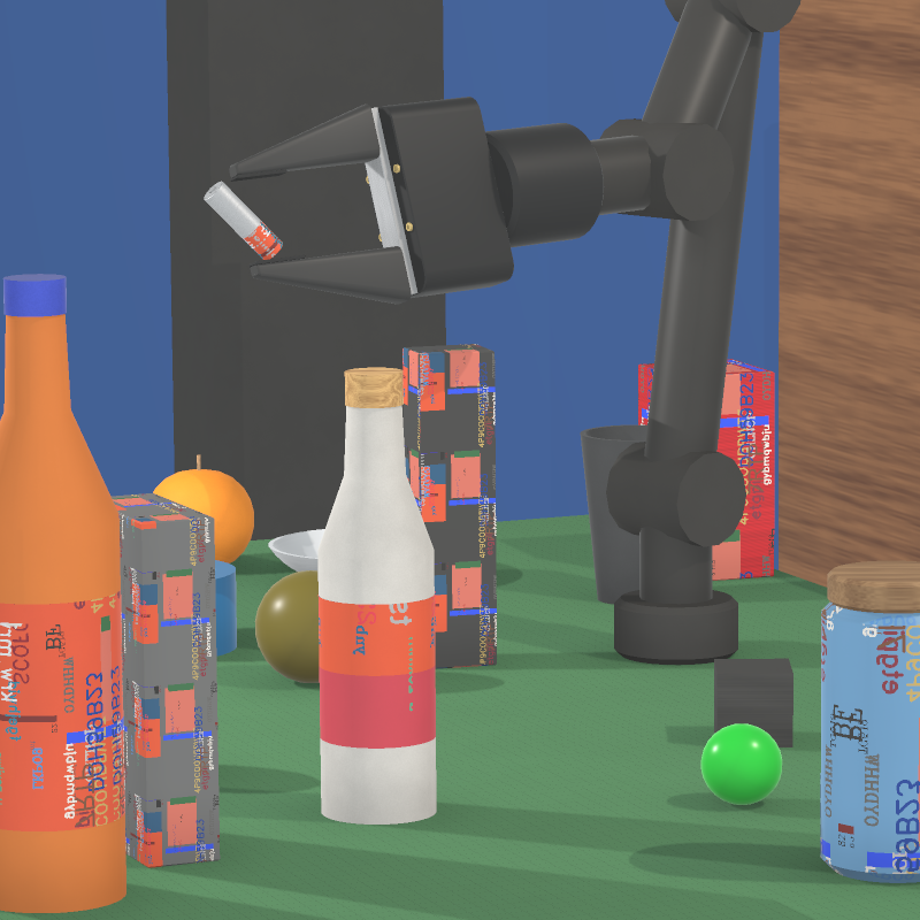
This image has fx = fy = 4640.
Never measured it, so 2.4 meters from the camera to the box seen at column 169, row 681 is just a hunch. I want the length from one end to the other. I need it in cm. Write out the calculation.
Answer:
Depth ≈ 231.1 cm
Opposite edges: (162, 497), (177, 864)
Apparent size = √((177 - 162)² + (864 - 497)²) = 367 px
Physical size = depth · apparent size / focal length = 231.1 · 367 / 4640 = 18.3 cm
